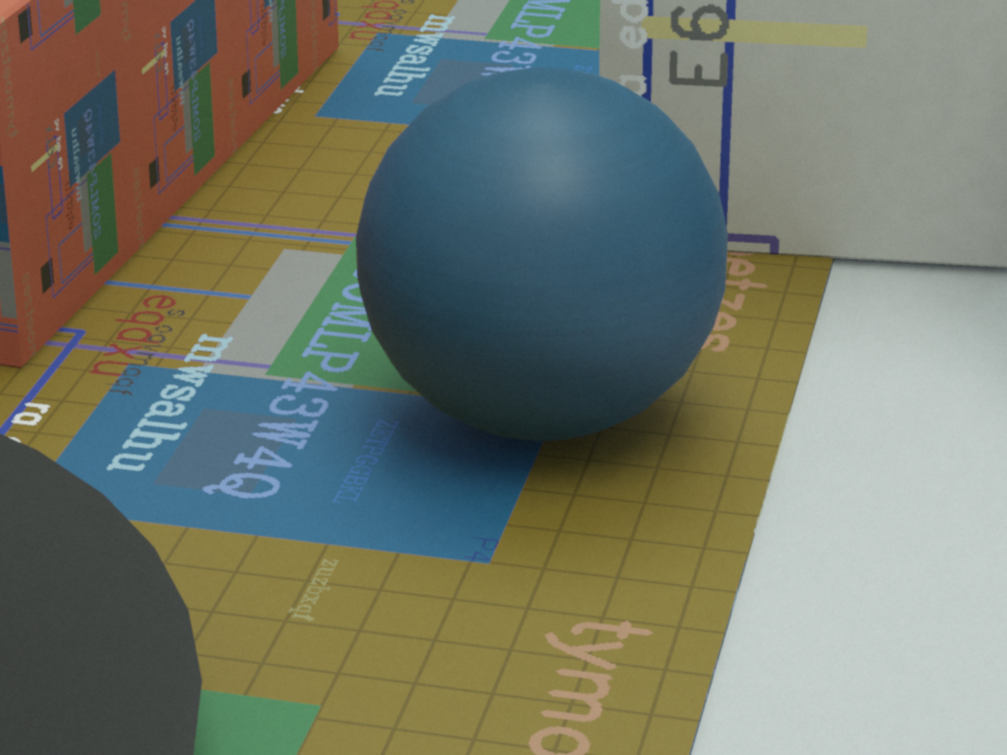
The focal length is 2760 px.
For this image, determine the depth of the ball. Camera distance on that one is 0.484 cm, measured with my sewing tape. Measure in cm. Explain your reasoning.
0.484 cm can't be right, so I'll go by the picture.
Real span ≈ 6.5 cm
Edge pixels: (410, 385), (673, 122)
Span in pixels = √((673 - 410)² + (385 - 122)²) = 372 px
Depth = focal length · real span / span in pixels = 2760 · 6.5 / 372 = 48.2 cm
